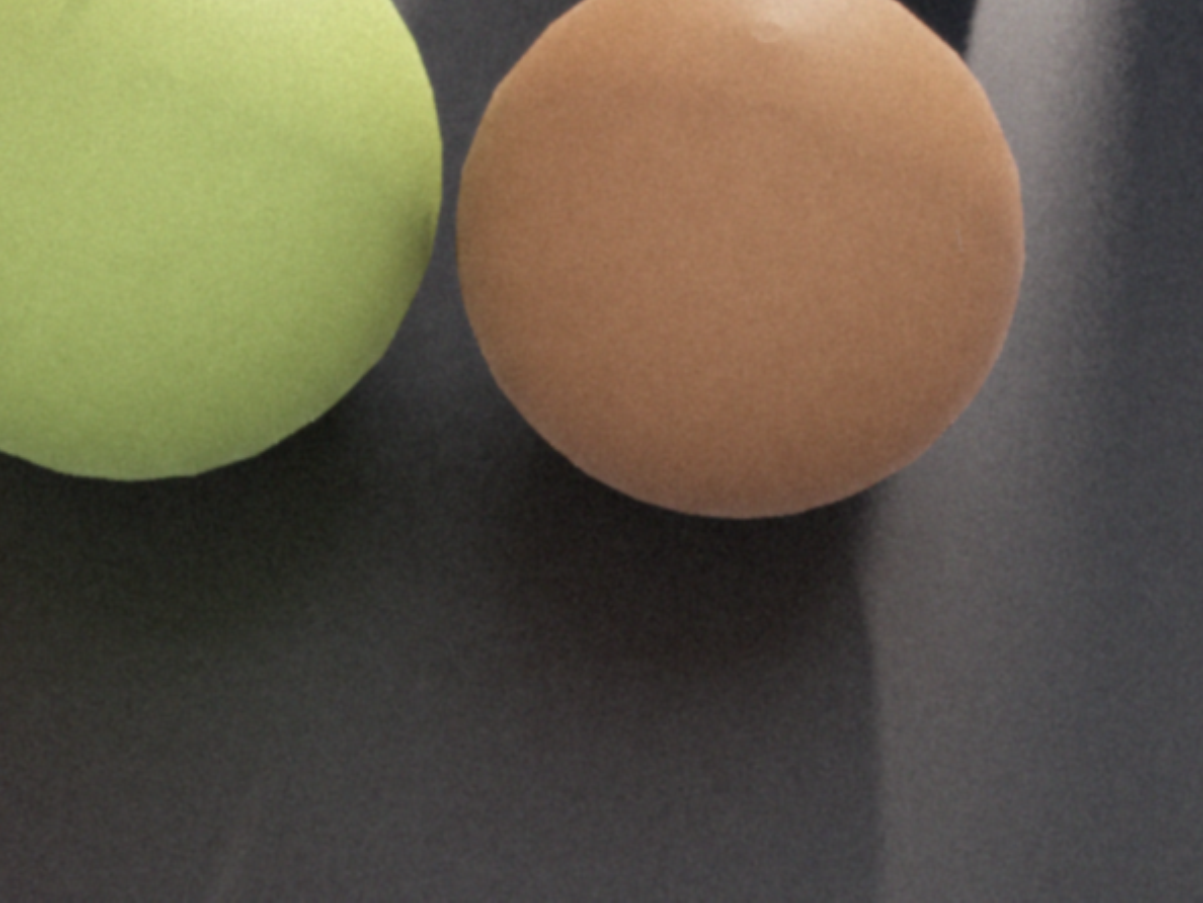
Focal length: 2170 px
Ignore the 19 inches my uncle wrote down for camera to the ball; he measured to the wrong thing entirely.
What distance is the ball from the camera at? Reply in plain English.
The distance between the lens and the ball is 8.9 inches.

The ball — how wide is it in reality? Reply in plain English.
Measured across, the ball comes to 2.5 inches.

